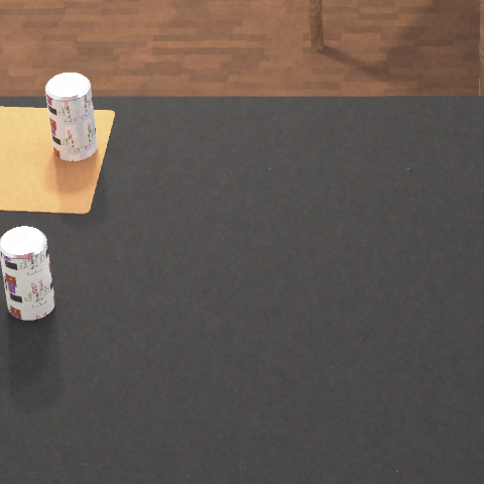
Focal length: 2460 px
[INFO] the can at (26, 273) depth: 332 cm.
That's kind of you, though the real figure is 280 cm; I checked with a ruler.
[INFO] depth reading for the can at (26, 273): 280 cm.
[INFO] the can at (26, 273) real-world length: 11 cm.
